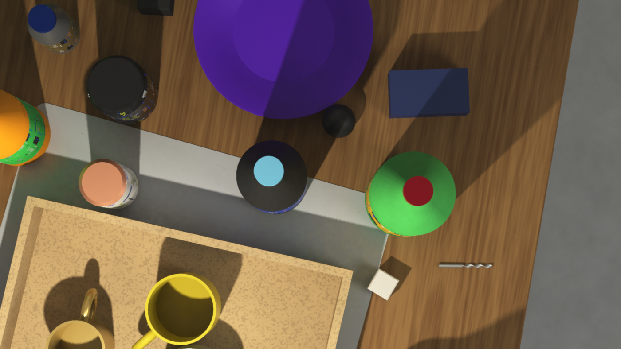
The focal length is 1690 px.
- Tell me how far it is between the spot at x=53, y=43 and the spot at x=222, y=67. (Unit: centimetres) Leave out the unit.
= 21
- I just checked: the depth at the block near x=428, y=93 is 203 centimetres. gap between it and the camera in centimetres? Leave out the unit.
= 203
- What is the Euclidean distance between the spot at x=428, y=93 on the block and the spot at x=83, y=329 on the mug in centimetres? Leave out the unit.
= 51
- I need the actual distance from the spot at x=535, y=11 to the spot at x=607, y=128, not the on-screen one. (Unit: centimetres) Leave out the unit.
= 101
